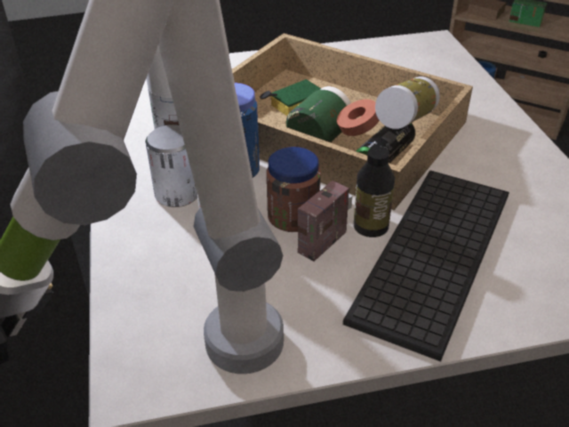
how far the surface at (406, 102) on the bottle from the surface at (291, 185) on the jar 9.8 inches
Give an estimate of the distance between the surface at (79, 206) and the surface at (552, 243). 28.4 inches
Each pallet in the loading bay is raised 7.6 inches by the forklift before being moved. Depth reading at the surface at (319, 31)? 141.5 inches
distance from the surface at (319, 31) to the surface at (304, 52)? 93.3 inches
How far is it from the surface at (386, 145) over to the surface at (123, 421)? 22.7 inches
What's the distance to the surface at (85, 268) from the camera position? 87.5 inches
